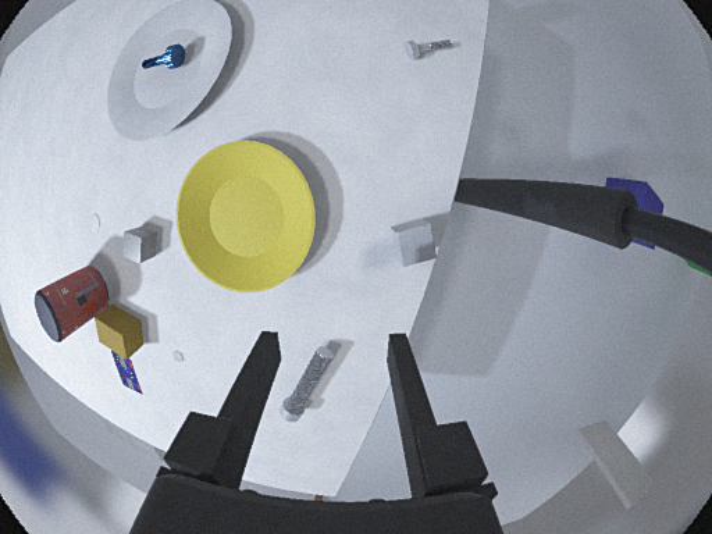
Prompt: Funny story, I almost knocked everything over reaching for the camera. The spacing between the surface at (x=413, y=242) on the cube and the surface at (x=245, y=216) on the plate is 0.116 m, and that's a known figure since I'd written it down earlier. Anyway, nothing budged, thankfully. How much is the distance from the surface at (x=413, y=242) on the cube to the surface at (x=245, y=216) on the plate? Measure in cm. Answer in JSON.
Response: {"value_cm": 11.6}

